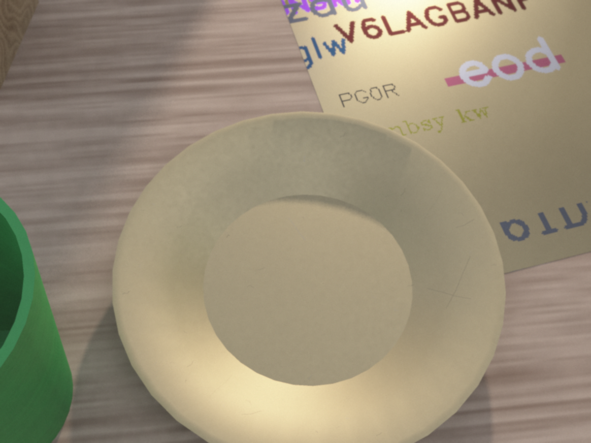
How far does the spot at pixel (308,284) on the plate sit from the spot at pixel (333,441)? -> 68 mm
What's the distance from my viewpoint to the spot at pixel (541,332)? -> 297 mm
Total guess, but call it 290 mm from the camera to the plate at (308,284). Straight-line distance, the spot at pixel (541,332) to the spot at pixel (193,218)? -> 153 mm
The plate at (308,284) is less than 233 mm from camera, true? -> no
